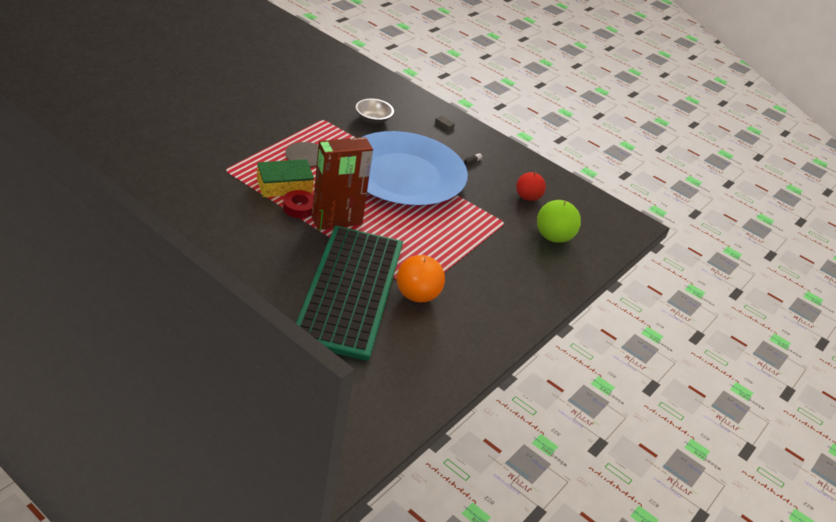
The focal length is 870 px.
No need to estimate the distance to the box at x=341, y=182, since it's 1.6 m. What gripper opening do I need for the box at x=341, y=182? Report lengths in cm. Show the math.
Depth = 160.0 cm, as given
Endpoints: (315, 181), (367, 186)
Size in the image = sqrt((367 - 315)**2 + (186 - 181)**2) = 52 px
Real size = depth * size in the image / focal length = 160.0 * 52 / 870 = 9.6 cm
